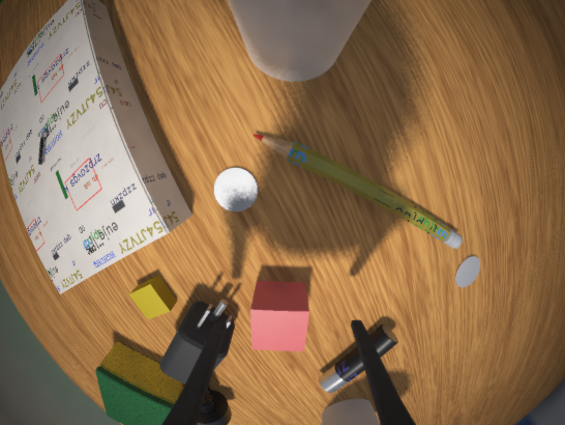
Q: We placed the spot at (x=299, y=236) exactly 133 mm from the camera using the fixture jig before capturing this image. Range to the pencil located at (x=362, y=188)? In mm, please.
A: 117
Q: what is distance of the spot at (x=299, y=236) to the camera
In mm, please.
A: 133
